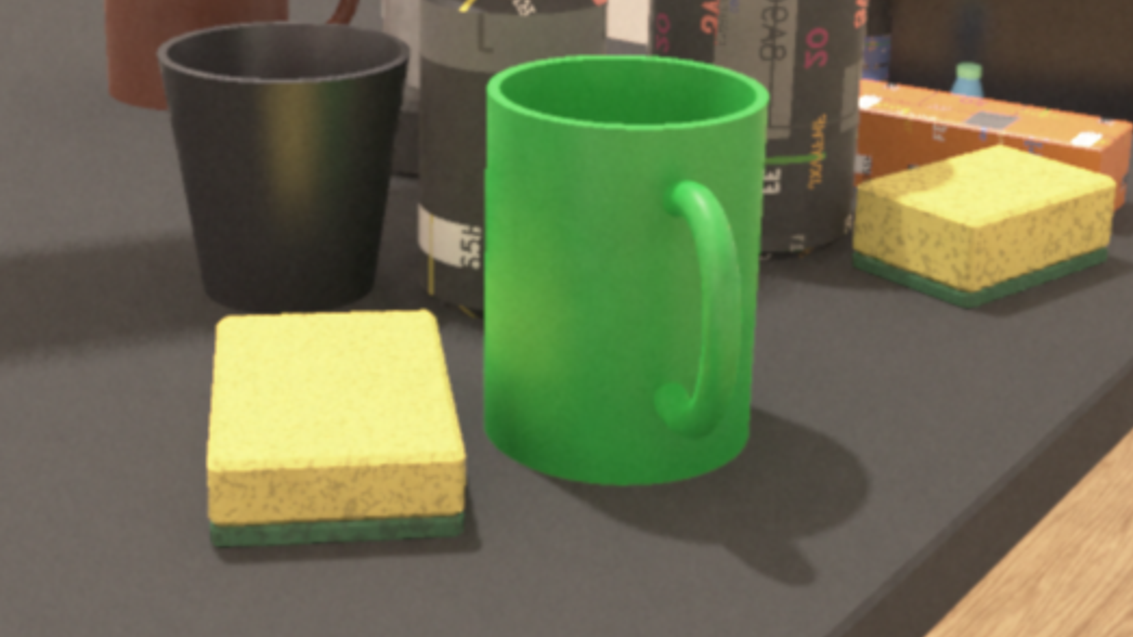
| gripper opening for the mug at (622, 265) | 0.078 meters |
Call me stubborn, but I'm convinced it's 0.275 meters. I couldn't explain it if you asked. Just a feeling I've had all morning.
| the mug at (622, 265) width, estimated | 0.078 meters |
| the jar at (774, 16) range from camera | 0.685 meters |
